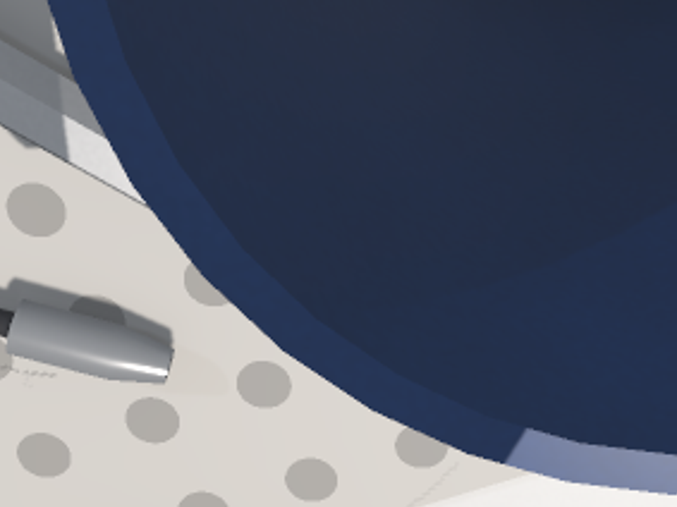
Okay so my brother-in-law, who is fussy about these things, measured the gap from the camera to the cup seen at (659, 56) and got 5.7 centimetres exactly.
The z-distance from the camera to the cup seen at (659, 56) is 5.7 centimetres.
